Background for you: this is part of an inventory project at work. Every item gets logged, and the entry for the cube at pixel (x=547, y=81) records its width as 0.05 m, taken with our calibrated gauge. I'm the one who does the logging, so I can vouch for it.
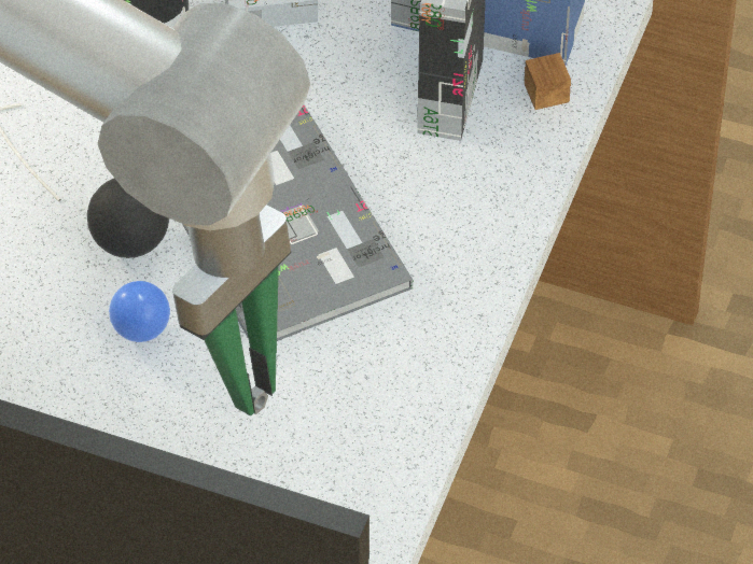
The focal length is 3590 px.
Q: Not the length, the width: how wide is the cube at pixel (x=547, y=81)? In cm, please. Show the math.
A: Real size = 5.0 cm (given)
No estimate is needed, so the answer is 5.0 cm.
